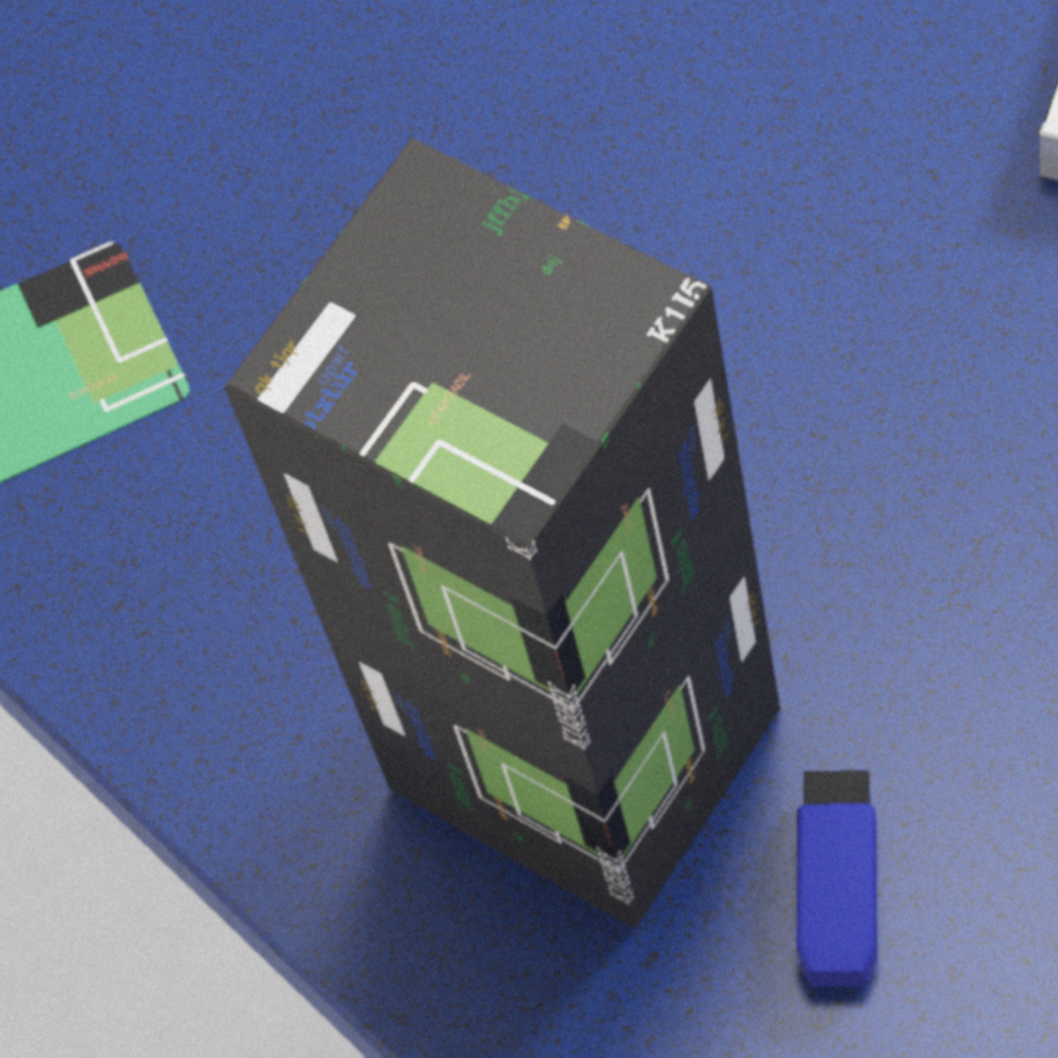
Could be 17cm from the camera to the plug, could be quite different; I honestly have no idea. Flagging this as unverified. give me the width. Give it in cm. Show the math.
Distance ≈ 87.3 cm
Endpoints: (797, 877), (877, 877)
Size in pixels = 877 − 797 = 80 px
Focal length ≈ 3690 px
Physical size = distance × size in pixels ÷ focal length = 87.3 × 80 ÷ 3690 = 1.9 cm
